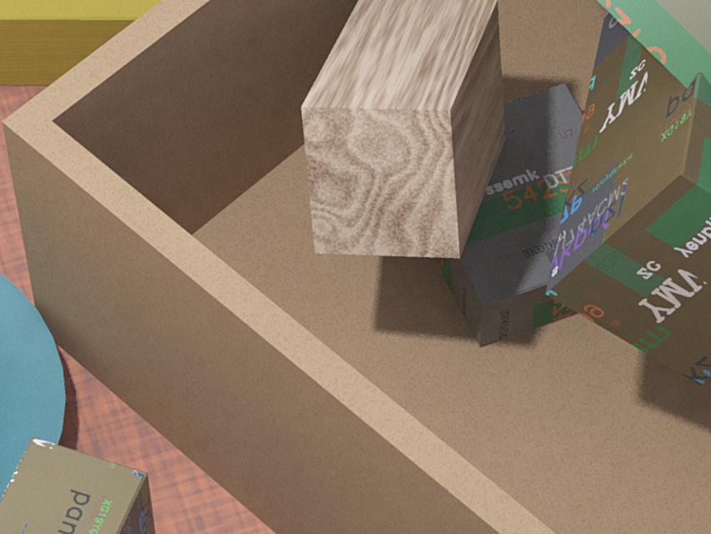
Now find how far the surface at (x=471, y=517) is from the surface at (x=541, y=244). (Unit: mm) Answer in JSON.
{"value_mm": 183}

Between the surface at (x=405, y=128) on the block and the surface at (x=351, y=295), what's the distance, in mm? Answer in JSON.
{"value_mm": 112}

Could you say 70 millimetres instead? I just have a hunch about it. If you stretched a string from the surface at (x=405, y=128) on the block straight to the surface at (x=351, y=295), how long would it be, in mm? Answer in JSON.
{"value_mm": 112}

